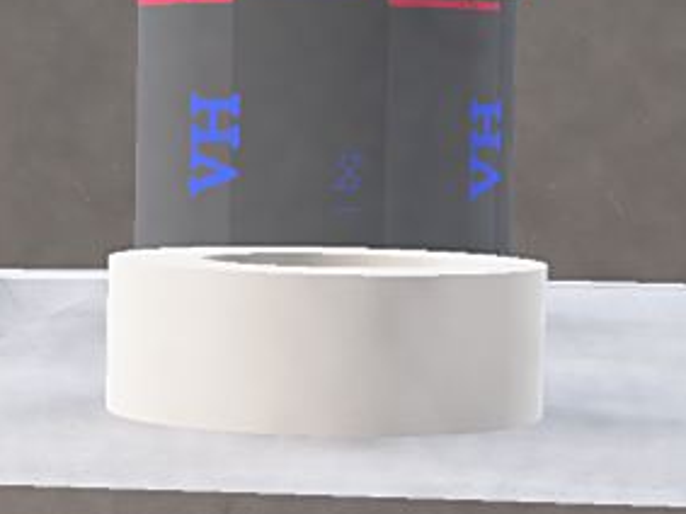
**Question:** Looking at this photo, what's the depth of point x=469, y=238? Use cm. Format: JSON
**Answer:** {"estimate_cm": 48.1}

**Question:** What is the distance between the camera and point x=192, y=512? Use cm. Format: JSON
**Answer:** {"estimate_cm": 27.6}

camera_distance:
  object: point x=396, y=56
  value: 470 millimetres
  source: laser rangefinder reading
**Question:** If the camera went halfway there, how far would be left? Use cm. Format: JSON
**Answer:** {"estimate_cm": 23.5}

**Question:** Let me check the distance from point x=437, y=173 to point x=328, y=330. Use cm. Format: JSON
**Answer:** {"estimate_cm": 15.3}

